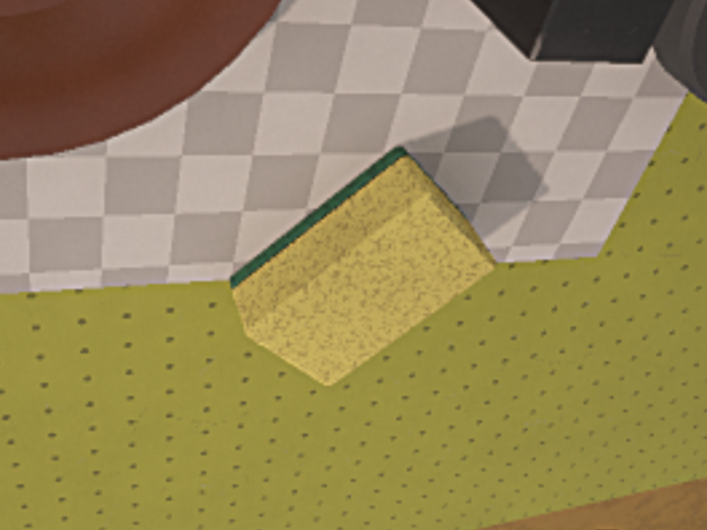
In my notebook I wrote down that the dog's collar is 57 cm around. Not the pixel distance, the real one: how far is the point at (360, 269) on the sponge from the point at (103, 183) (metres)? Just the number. 0.095
